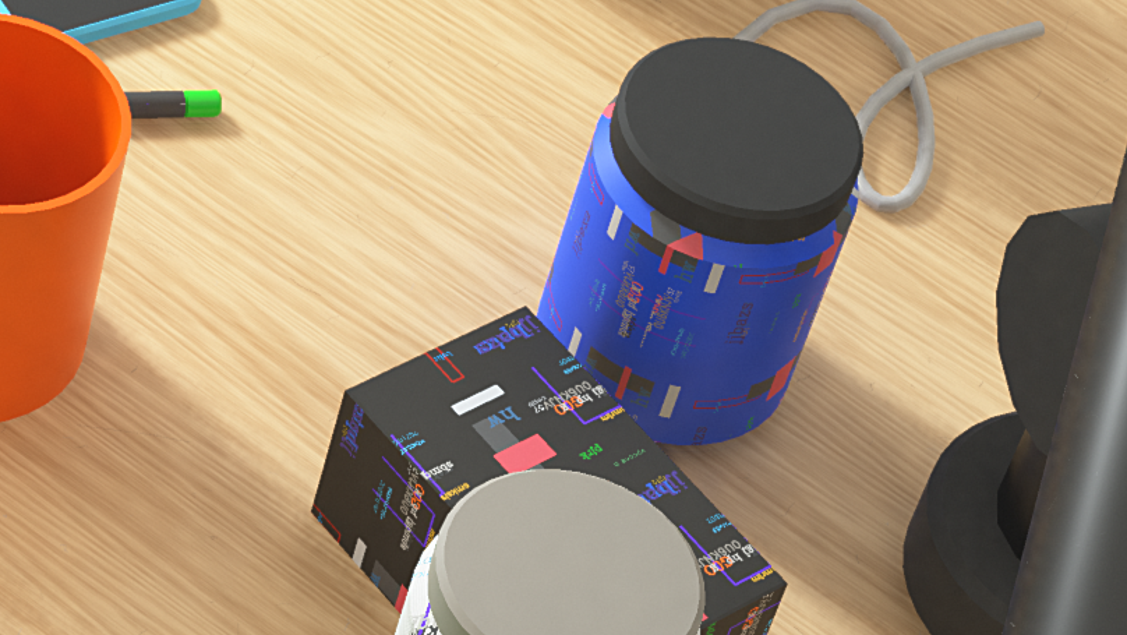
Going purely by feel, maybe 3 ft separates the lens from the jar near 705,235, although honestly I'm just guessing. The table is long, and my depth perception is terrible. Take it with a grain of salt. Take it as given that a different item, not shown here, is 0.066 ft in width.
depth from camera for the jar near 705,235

4 ft

